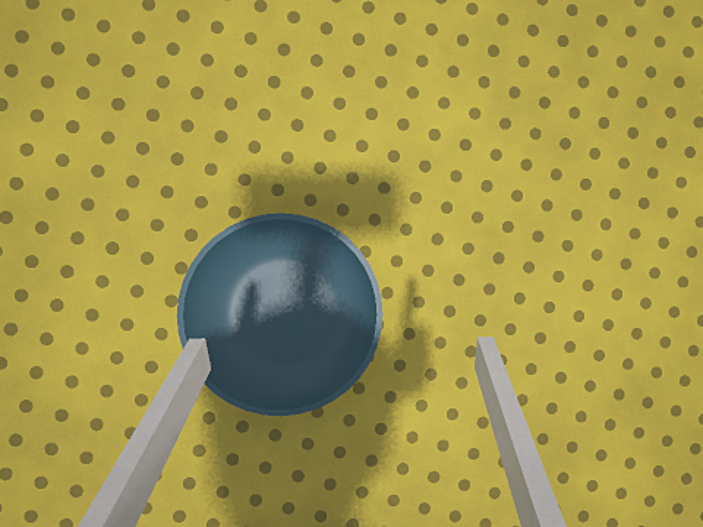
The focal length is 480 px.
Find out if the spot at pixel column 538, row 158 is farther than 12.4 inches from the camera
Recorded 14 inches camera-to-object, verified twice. Yes.
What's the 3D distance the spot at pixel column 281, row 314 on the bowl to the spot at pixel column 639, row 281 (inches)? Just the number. 10.7
